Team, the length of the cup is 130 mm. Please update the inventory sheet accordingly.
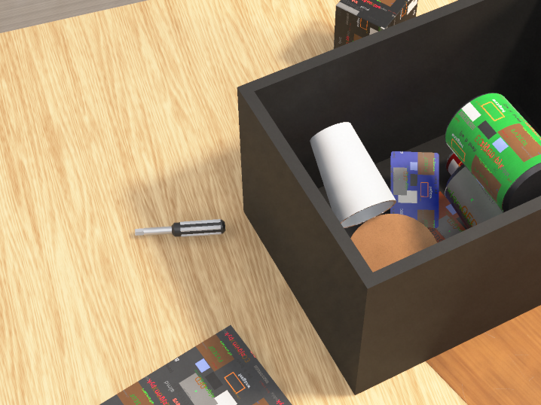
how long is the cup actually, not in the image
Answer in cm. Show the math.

Real span ≈ 13.0 cm (given)
No estimate is needed, so the answer is 13.0 cm.
